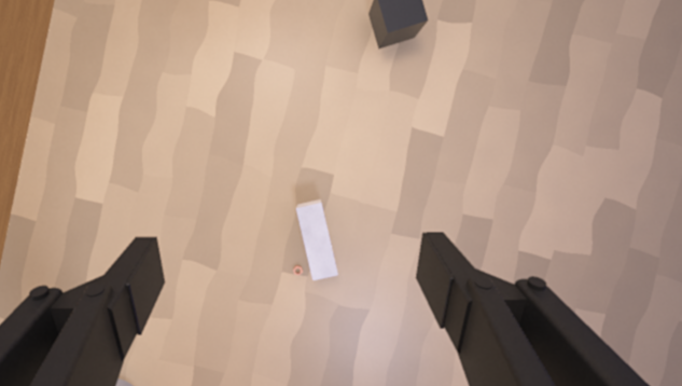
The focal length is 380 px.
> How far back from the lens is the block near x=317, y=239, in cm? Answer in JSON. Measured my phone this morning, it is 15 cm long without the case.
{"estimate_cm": 39.3}
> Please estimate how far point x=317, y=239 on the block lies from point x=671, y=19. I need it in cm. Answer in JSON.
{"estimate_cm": 45}
